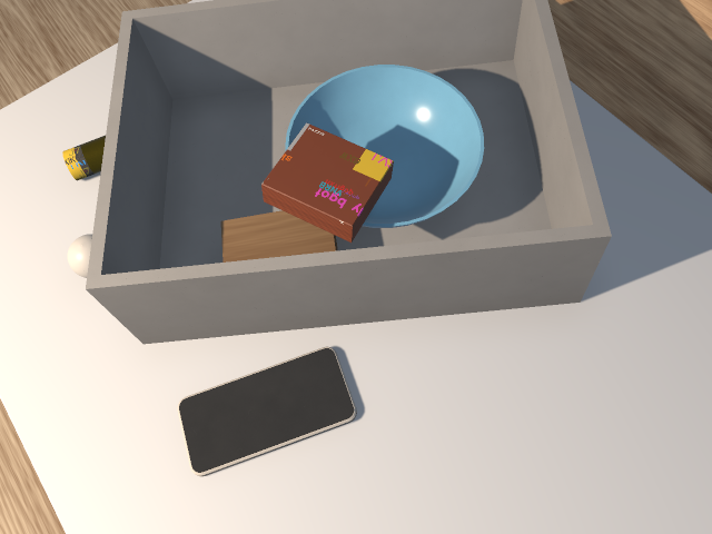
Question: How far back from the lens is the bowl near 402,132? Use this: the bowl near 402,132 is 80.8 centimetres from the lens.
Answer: Based on your figure, 80.8 centimetres.

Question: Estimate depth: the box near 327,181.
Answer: The depth is 67.9 centimetres.

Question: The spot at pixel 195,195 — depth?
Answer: 83.2 centimetres from the camera.

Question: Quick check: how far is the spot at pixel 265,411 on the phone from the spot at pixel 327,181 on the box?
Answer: Straight line: 24 centimetres.

